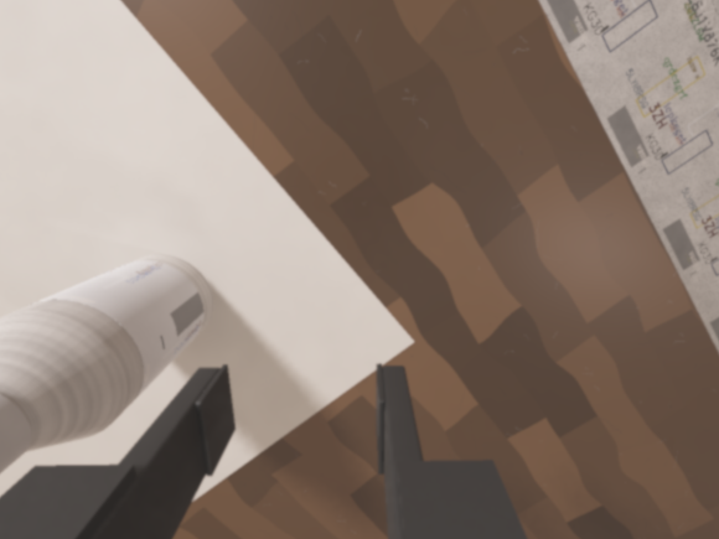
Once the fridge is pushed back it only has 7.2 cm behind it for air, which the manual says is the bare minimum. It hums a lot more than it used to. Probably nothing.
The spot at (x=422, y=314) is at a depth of 22.9 cm.
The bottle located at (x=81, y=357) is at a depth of 13.2 cm.
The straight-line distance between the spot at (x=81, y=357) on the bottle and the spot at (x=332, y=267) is 12.6 cm.
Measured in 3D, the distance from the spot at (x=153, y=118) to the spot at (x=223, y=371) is 17 cm.
